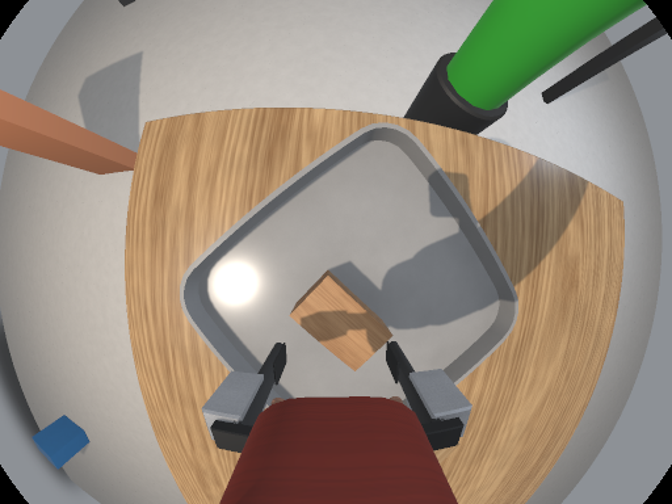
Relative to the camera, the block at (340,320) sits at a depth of 164 mm.
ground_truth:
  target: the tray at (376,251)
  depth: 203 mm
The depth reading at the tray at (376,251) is 203 mm.
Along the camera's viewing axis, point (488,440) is 219 mm out.
